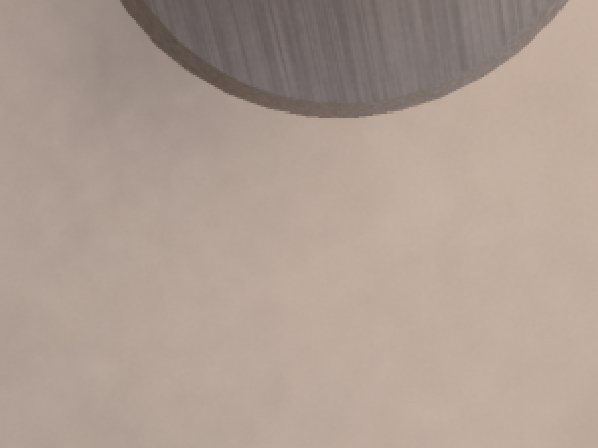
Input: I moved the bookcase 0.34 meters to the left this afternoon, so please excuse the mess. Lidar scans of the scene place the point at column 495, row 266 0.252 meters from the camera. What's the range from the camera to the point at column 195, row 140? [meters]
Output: The point at column 195, row 140 is at a depth of 0.233 meters.
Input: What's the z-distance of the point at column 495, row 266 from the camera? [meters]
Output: The range from the camera to the point at column 495, row 266 is 0.252 meters.
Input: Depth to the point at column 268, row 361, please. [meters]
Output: The distance between the lens and the point at column 268, row 361 is 0.263 meters.
